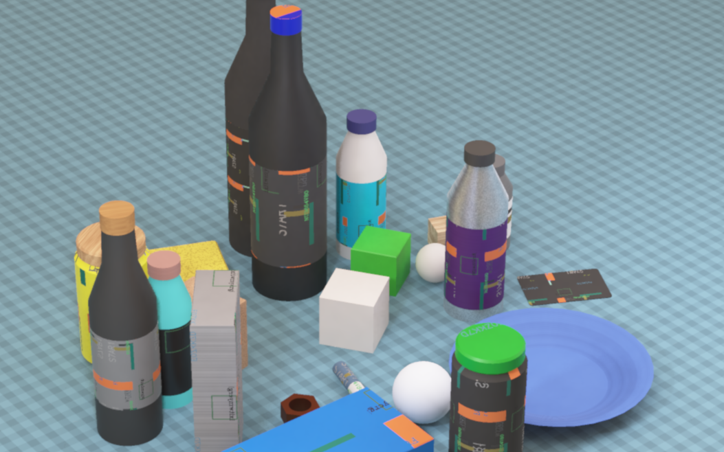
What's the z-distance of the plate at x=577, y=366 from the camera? Looks like 2 m.
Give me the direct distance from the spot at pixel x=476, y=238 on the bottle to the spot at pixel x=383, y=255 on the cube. They're about 0.11 m apart.
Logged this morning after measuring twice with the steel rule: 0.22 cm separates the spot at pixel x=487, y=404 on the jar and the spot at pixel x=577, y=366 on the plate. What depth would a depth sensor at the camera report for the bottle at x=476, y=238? Estimated at 2.01 m.
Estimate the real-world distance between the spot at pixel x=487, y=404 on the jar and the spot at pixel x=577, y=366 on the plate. About 0.22 m, going by the photo. Is 0.22 cm a typo?
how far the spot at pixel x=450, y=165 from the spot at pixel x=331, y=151 Just about 0.14 m.
